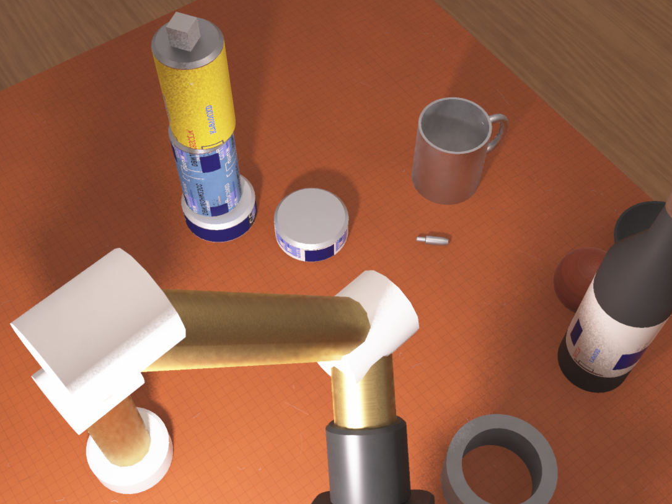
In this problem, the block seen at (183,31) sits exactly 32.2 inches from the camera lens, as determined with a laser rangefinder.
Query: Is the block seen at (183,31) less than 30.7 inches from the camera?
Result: no
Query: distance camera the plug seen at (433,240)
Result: 42 inches from the camera.
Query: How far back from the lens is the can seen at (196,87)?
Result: The camera is 33.6 inches from the can seen at (196,87).
